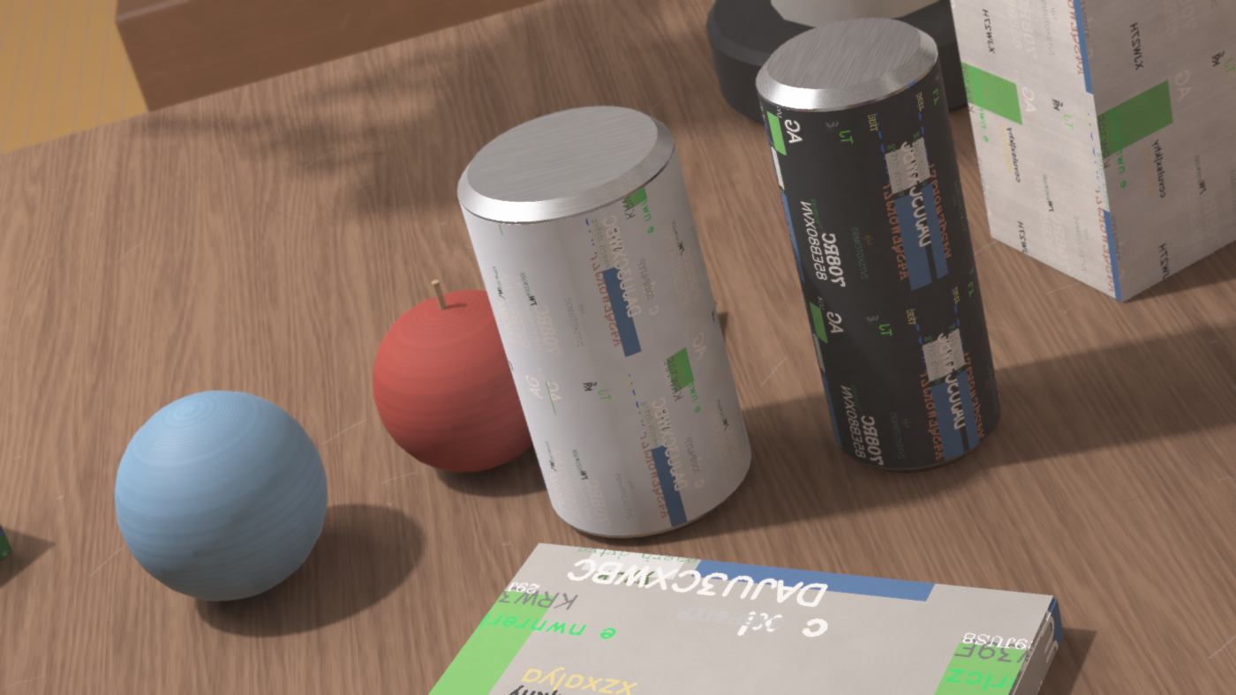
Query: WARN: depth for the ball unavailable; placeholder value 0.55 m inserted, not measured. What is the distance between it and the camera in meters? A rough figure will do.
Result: 0.7 m
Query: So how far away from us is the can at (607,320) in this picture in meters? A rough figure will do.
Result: 0.67 m
